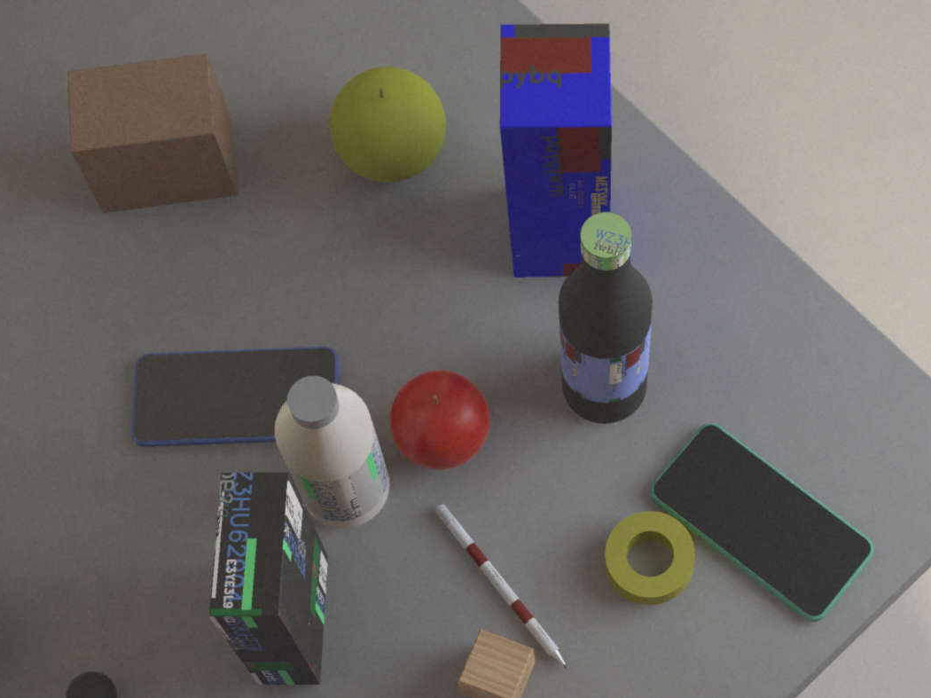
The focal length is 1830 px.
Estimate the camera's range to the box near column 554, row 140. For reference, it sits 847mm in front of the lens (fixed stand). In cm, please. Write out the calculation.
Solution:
Distance: about 84.7 cm (from the question)
There's nothing to calculate: the depth is 84.7 cm.
